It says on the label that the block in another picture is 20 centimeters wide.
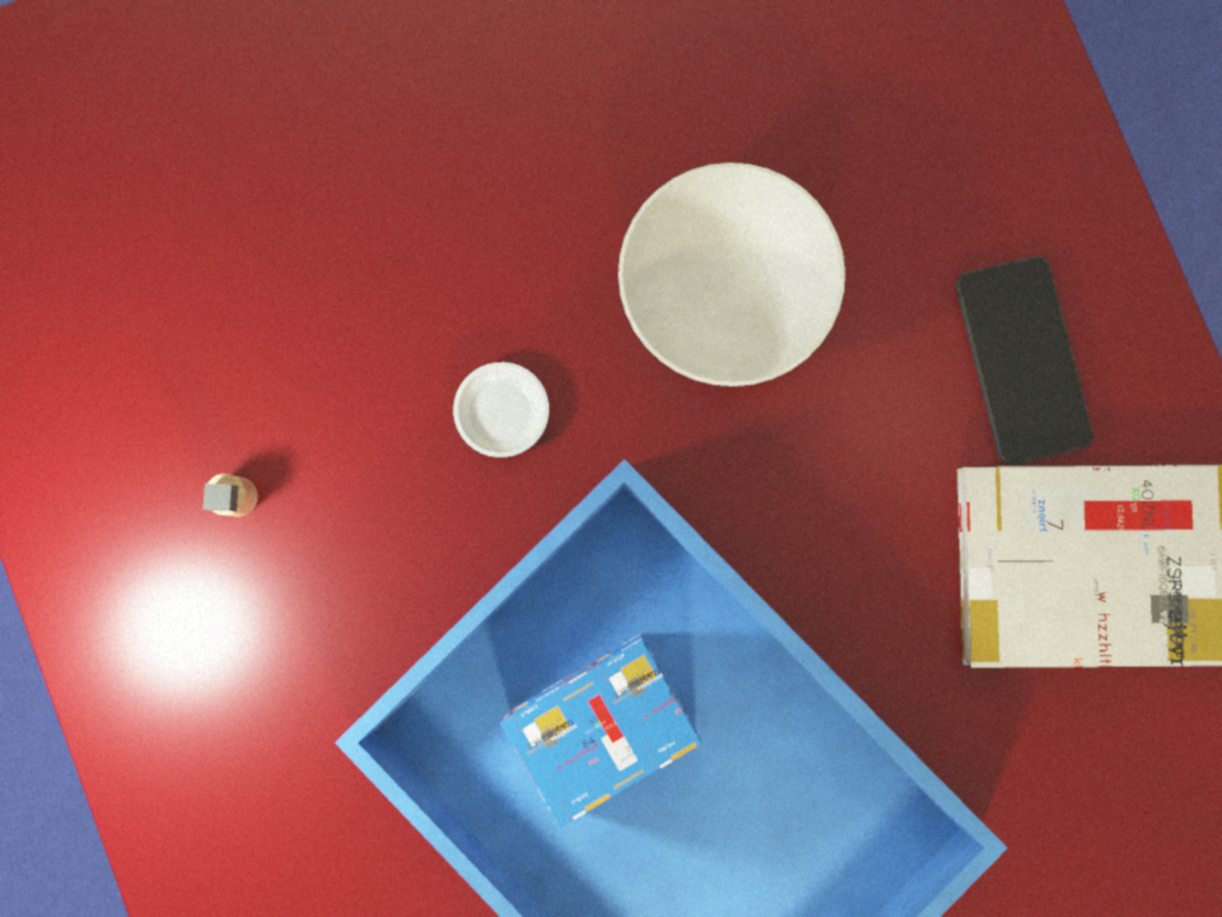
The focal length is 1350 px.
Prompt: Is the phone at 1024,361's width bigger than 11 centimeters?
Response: nope

